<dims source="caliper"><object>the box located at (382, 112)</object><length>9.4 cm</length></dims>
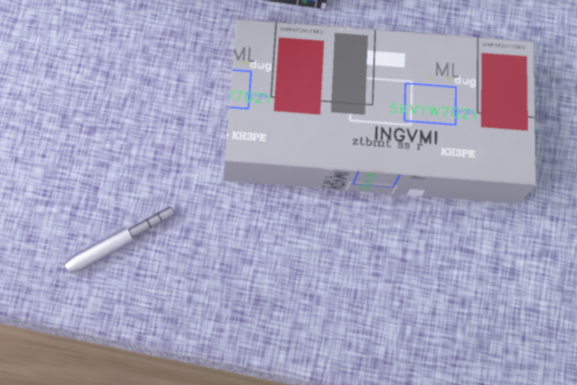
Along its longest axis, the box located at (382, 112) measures 9.4 cm.
